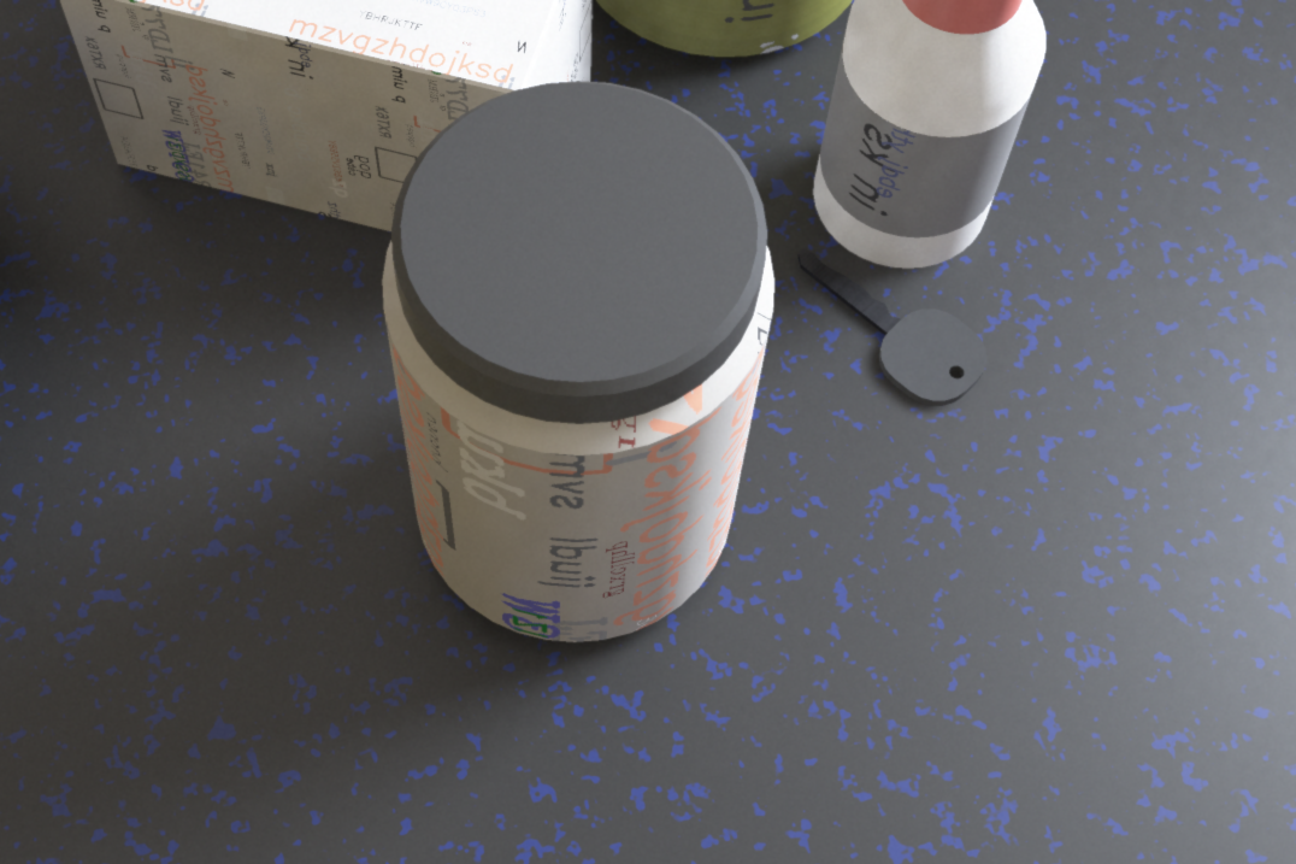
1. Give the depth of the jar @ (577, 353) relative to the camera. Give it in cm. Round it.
About 35cm.
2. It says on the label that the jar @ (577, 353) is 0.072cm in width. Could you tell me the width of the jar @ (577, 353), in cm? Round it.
Roughly 8cm. The 0.072cm figure must have the wrong number or unit.
